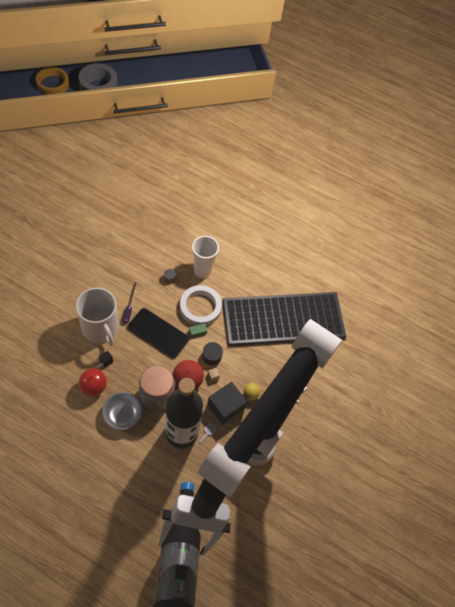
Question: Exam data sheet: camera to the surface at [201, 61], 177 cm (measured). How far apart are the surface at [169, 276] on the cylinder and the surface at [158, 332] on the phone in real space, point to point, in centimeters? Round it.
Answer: 13

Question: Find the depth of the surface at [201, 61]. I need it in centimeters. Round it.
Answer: 177

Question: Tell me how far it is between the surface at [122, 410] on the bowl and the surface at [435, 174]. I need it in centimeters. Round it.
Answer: 101

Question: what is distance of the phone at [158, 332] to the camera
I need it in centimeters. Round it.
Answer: 138

